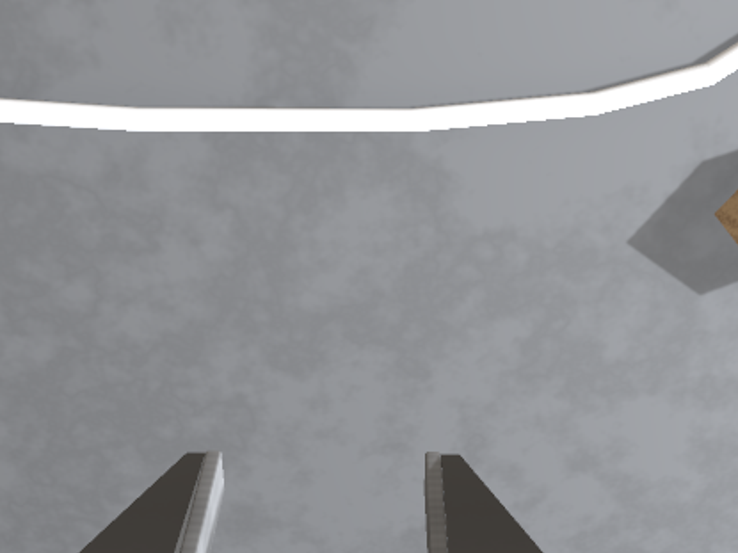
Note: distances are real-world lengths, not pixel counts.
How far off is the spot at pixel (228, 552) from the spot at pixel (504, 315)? 0.11 metres
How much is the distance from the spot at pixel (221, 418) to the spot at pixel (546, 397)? 0.08 metres
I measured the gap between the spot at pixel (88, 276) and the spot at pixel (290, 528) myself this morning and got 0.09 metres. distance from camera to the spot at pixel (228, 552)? 0.27 metres
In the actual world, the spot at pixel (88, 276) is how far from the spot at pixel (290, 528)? 0.09 metres
